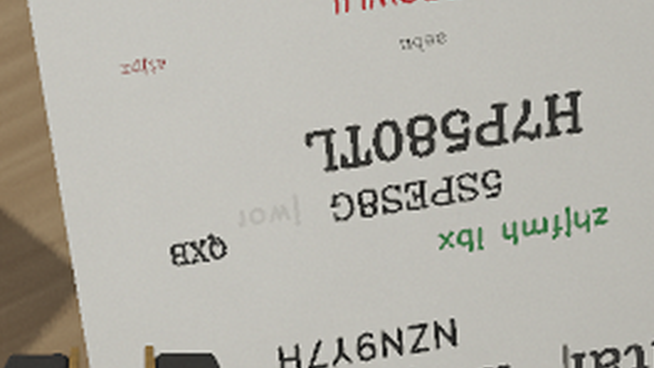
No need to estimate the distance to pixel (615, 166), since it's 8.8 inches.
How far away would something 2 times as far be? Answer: 17.6 inches
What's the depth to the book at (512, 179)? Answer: 8.6 inches
